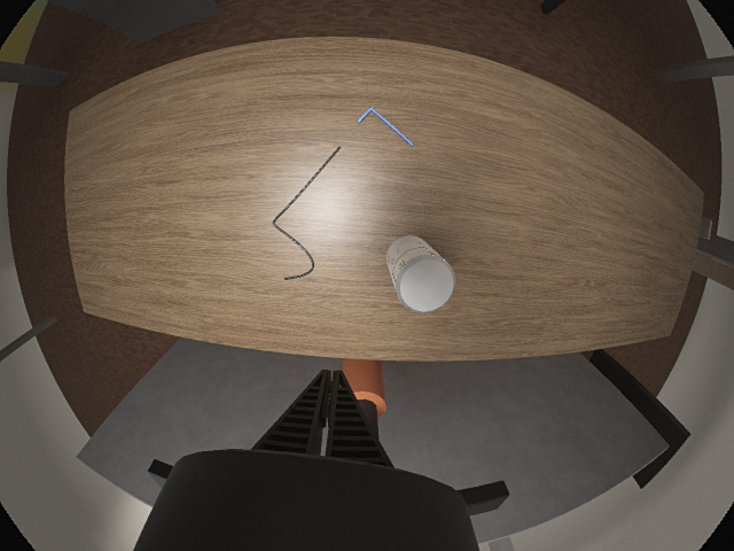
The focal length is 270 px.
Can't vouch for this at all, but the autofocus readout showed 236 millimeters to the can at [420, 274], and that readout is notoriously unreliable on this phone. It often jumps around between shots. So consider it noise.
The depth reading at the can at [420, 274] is 271 millimeters.
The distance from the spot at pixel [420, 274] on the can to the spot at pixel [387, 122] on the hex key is 216 millimeters.
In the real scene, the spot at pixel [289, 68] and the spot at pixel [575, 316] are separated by 680 millimeters, point to point.
